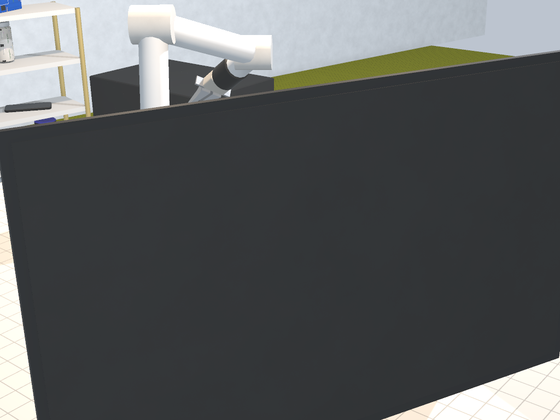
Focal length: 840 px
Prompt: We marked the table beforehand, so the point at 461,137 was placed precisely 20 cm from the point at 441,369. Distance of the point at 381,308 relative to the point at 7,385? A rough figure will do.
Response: 46 cm.

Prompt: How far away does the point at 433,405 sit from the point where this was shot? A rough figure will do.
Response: 85 cm.

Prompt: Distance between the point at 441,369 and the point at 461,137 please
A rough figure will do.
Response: 20 cm.

